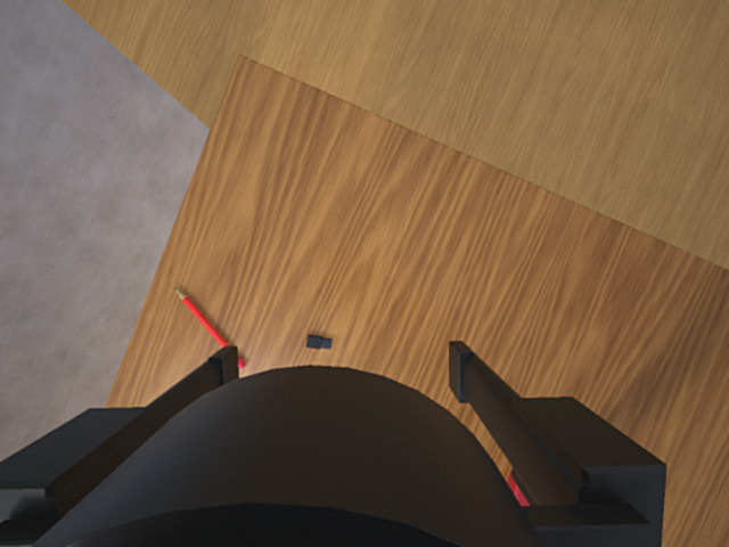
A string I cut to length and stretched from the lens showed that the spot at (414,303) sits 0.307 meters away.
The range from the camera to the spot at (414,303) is 0.307 meters.
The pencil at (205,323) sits 0.295 meters from the camera.
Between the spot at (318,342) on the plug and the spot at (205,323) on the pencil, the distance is 0.106 meters.
